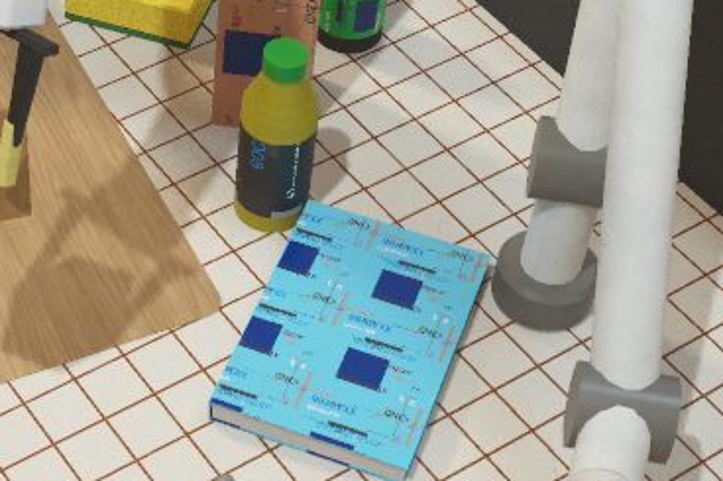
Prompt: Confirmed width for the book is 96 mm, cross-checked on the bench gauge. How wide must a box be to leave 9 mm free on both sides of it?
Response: 114 mm

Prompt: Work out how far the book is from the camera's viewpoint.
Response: 838 mm

